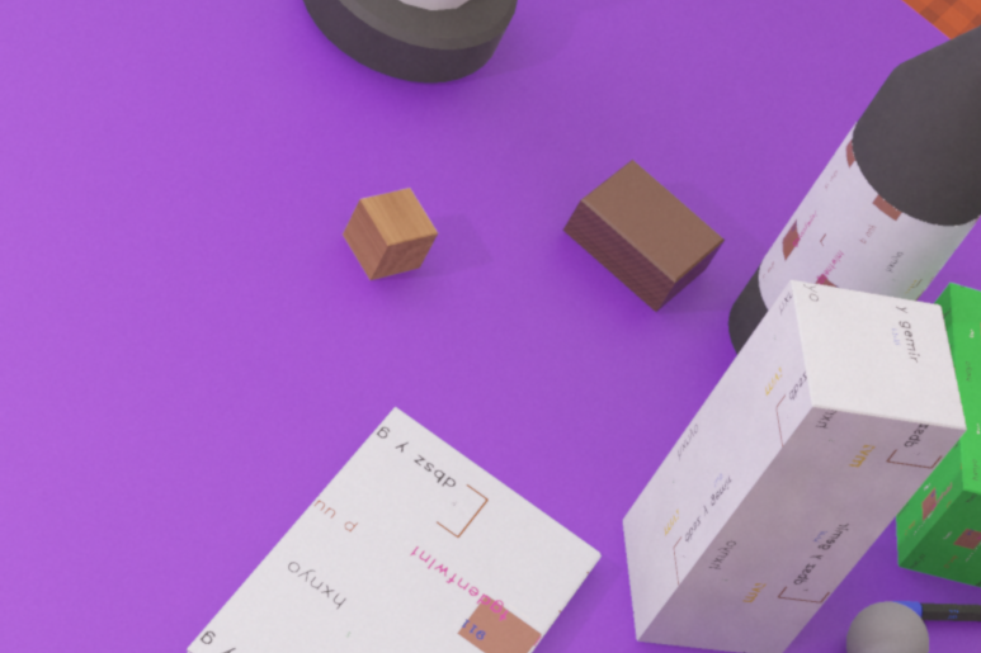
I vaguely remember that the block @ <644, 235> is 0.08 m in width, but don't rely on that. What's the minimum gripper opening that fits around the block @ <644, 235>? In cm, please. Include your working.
Distance ≈ 140.8 cm
Opposite edges: (593, 190), (693, 278)
Apparent size = √((693 − 593)² + (278 − 190)²) = 133 px
Focal length ≈ 2750 px
Real size = distance × apparent size / focal length = 140.8 × 133 / 2750 = 6.8 cm
